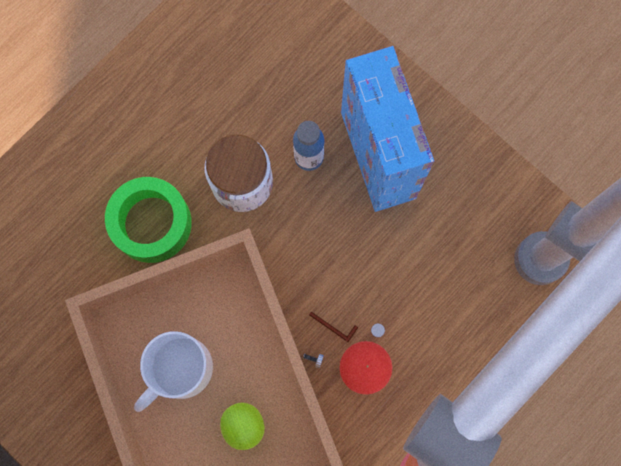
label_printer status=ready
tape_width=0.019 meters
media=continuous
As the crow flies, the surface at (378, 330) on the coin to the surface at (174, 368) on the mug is 0.285 meters.
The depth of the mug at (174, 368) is 1.258 meters.
